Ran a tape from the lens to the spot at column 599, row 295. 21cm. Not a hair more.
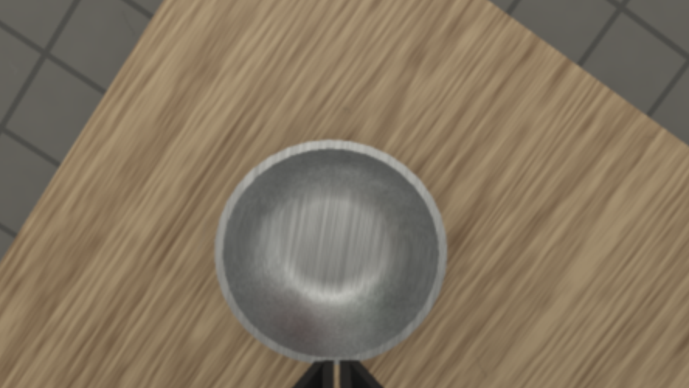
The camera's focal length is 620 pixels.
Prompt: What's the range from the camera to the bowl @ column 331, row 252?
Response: around 20.2cm

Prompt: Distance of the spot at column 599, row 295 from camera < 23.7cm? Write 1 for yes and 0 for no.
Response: 1

